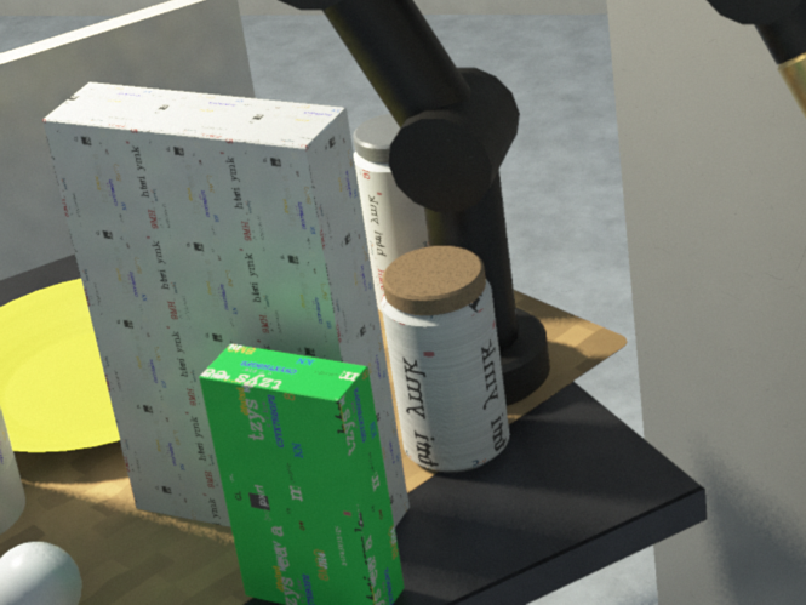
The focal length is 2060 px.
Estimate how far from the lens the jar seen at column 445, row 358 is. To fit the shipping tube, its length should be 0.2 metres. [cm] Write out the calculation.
Real span ≈ 15.2 cm
Edges: (430, 248), (458, 470)
Span in pixels = sqrt((458 - 430)^2 + (470 - 248)^2) = 224 px
Distance = focal length * real span / span in pixels = 2060 * 15.2 / 224 = 139.8 cm
